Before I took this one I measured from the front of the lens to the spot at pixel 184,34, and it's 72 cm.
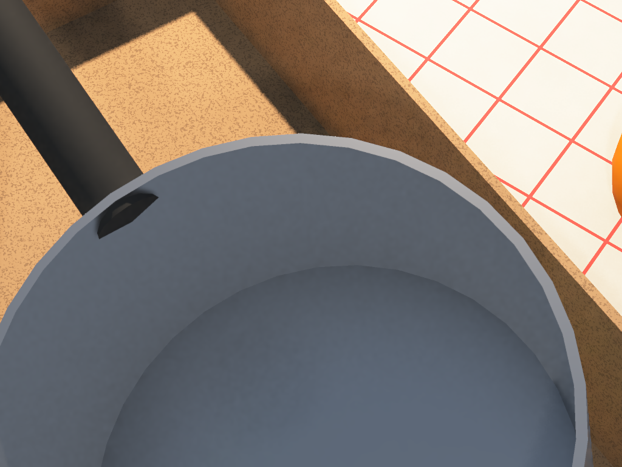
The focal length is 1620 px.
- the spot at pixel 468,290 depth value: 53 cm
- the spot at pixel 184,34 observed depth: 72 cm
